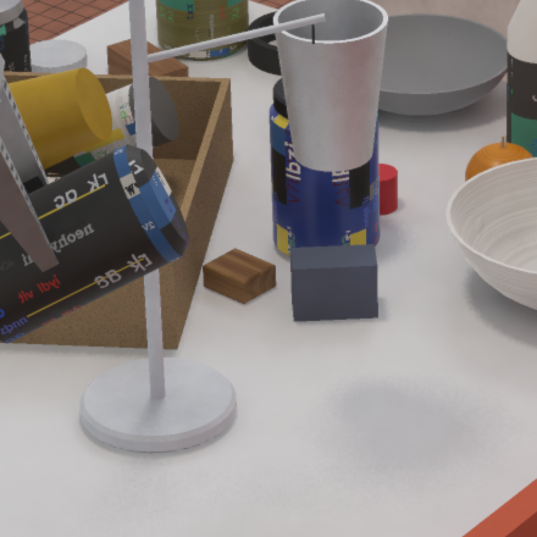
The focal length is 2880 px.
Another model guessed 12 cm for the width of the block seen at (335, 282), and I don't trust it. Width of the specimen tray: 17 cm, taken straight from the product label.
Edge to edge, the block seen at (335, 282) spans 6 cm.
